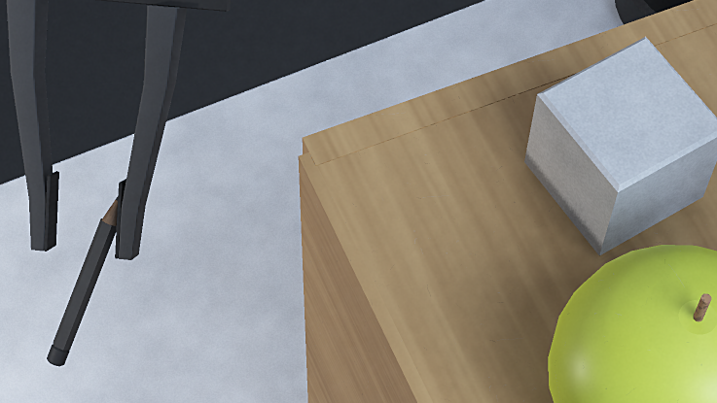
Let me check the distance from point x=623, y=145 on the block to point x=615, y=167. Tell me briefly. About 0.8 cm, straight-line.
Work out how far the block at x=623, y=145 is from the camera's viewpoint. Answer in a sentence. It's 45.1 cm away.
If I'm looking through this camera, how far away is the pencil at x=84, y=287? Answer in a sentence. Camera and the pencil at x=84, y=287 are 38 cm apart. It's 38 cm, as stated.
